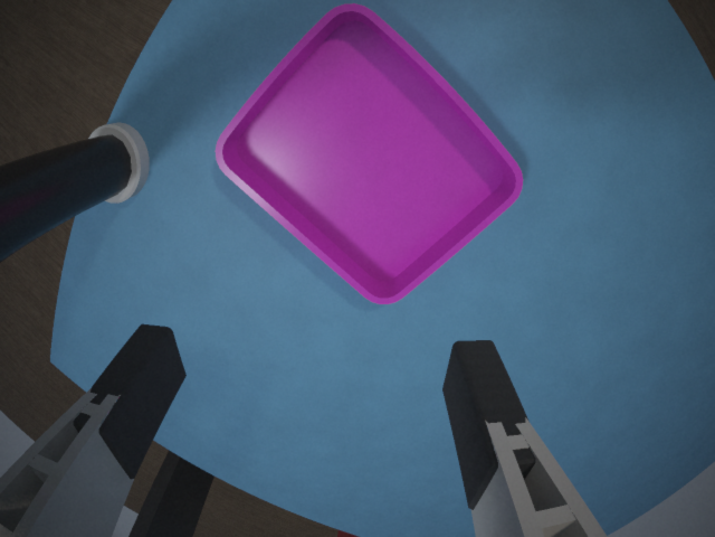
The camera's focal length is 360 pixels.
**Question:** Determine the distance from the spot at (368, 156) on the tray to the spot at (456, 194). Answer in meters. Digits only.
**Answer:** 0.09

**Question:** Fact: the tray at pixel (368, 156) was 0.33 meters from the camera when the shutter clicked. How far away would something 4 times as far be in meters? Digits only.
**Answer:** 1.32

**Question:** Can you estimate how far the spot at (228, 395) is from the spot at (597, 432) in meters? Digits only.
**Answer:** 0.64

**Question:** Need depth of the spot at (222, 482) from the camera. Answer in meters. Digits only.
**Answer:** 2.15

